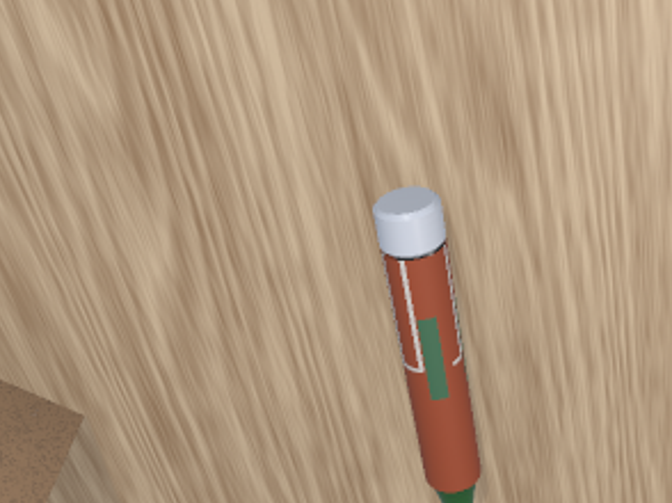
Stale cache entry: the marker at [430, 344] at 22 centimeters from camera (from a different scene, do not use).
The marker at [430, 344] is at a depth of 19.4 centimeters.
